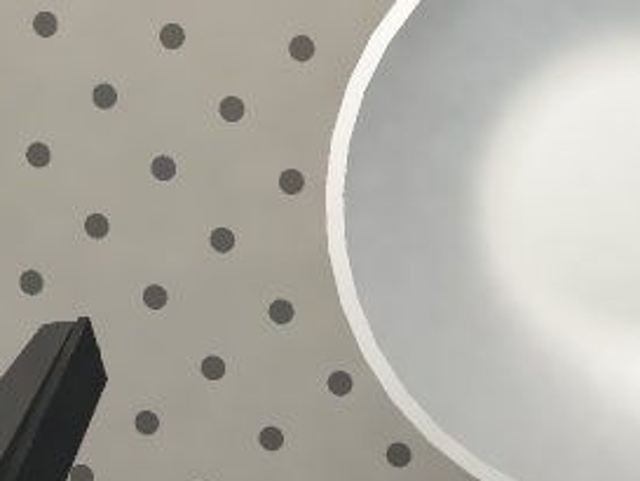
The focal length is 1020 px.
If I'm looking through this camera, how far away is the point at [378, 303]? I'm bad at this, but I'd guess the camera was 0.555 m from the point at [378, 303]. 0.18 m
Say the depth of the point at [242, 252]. 0.208 m
